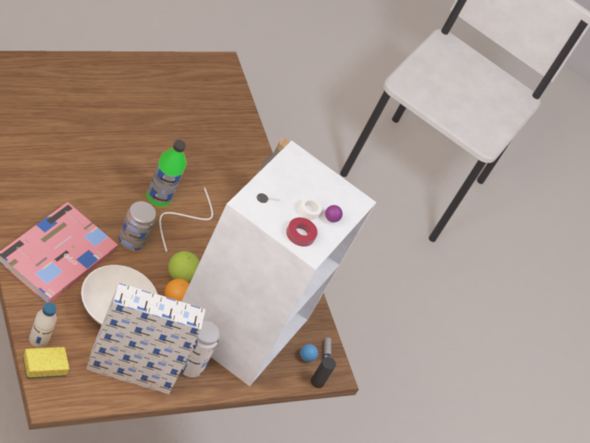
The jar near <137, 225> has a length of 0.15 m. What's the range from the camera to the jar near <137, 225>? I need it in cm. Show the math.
Physical size ≈ 15.0 cm (as stated)
Edge pixels: (128, 248), (146, 202)
Size in pixels = √((146 − 128)² + (248 − 202)²) = 49 px
Focal length ≈ 1480 px
Depth = focal length × physical size / size in pixels = 1480 × 15.0 / 49 = 453.1 cm
